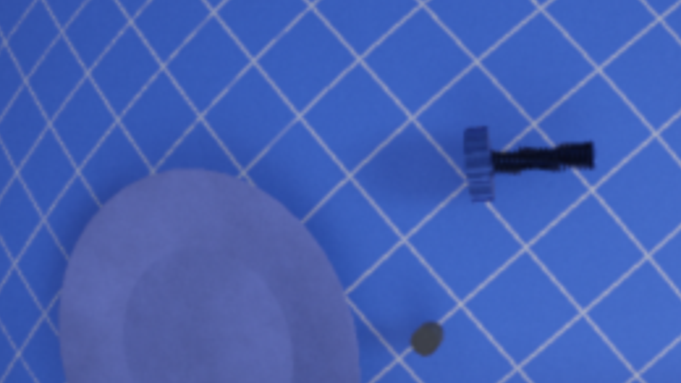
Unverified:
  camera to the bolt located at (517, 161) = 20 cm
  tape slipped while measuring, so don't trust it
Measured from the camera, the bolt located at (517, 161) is 36.4 cm away.
